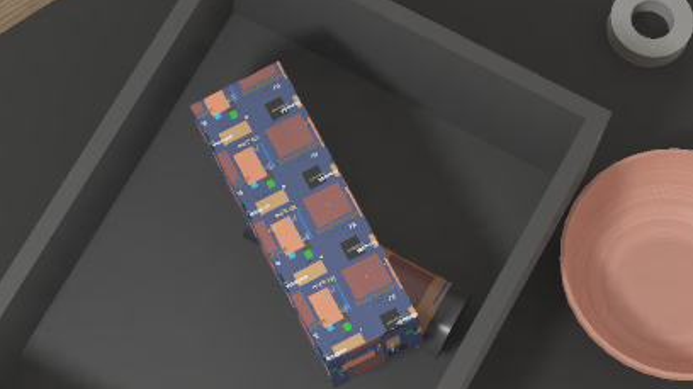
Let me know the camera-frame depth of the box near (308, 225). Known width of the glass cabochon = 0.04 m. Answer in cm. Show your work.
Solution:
True size ≈ 21.6 cm
Opposite edges: (235, 84), (382, 363)
Apparent size = sqrt((382 - 235)^2 + (363 - 84)^2) = 315 px
Focal length ≈ 2390 px
Depth = focal length * true size / apparent size = 2390 * 21.6 / 315 = 163.9 cm
